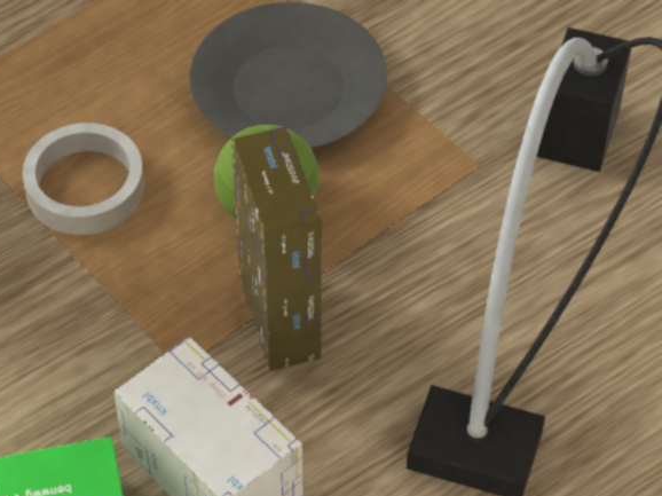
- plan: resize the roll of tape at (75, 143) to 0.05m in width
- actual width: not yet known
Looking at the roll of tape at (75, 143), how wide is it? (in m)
Around 0.09m

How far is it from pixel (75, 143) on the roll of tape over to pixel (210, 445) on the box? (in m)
Around 0.35m

